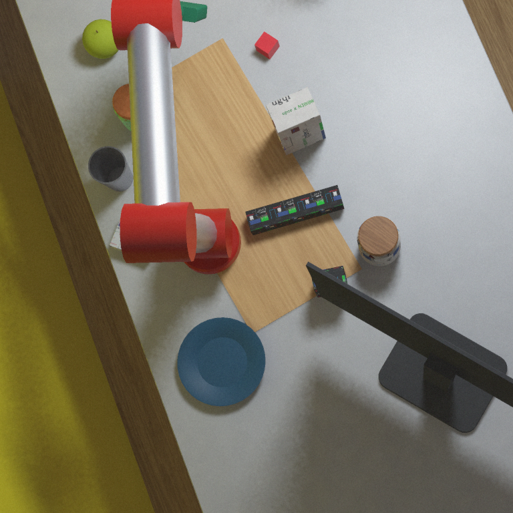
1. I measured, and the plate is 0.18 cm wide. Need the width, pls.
Roughly 0.18 metres. The 0.18 cm figure must have the wrong number or unit.
